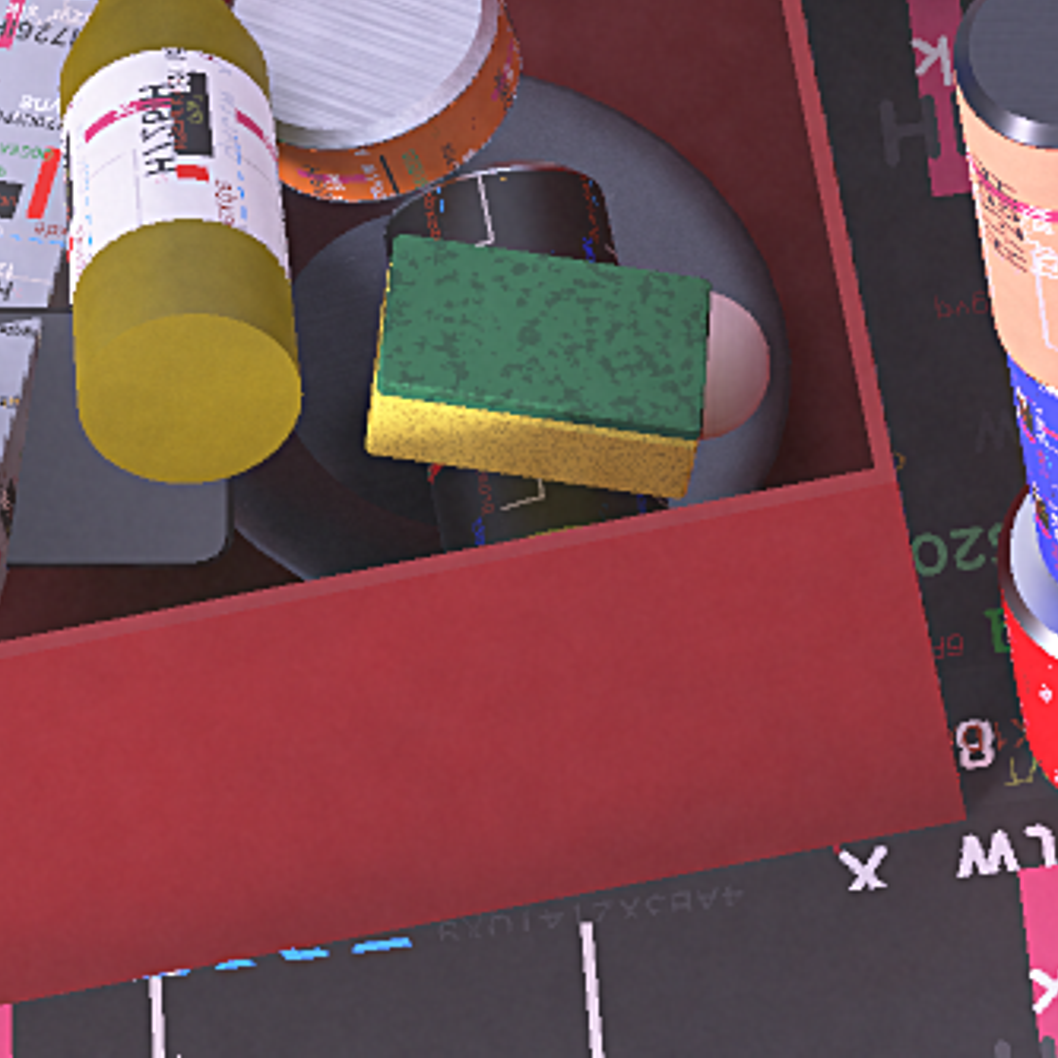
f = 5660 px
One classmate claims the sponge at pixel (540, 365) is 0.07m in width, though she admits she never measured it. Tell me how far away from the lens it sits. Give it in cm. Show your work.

Real size ≈ 6.3 cm
Edges: (526, 473), (558, 257)
Size in pixels = sqrt((558 - 526)^2 + (473 - 257)^2) = 218 px
Distance from the camera = focal length * real size / size in pixels = 5660 * 6.3 / 218 = 163.6 cm
